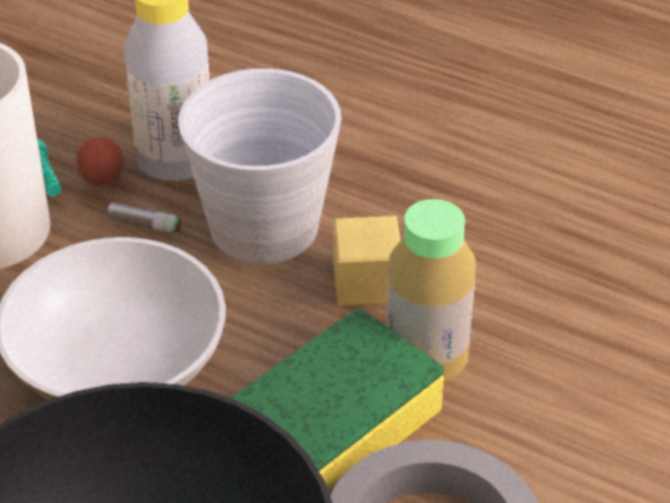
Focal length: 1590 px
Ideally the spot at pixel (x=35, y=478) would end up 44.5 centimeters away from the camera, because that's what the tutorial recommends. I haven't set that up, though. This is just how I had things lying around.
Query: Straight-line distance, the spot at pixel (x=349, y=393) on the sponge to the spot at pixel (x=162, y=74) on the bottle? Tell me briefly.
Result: 23.6 centimeters
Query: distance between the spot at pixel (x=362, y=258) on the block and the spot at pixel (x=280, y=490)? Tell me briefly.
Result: ~17.6 centimeters
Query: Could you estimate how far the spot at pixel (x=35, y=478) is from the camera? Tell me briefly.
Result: 75 centimeters, roughly.
